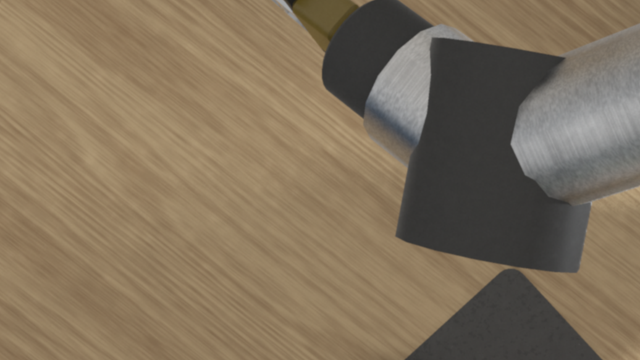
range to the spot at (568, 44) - 1.295m.
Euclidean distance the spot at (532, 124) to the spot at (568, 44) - 0.545m.
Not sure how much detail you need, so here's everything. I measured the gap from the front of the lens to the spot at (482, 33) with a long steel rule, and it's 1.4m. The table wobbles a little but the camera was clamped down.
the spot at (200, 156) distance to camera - 1.411m.
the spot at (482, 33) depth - 1.4m.
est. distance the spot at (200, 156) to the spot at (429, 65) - 0.559m.
